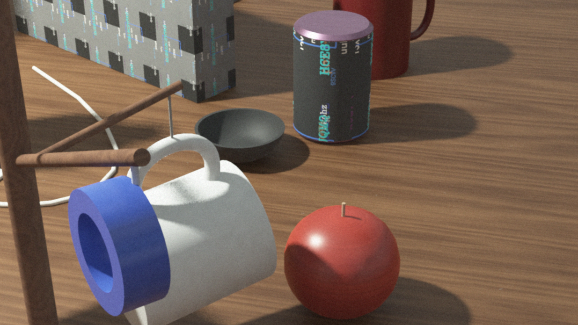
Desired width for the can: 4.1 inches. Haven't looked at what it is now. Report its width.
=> 2.8 inches wide.
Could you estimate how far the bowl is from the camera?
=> Roughly 35.2 inches from the viewpoint.
